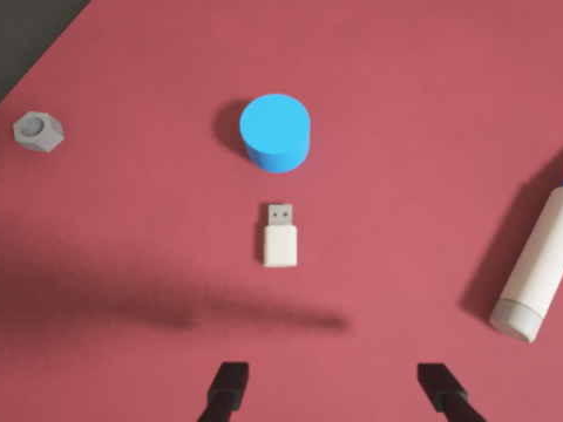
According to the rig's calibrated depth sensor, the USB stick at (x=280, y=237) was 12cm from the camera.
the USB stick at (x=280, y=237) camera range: 12cm
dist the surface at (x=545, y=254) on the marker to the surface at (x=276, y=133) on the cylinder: 10.6cm
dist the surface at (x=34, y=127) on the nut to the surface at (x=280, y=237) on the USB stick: 11.9cm
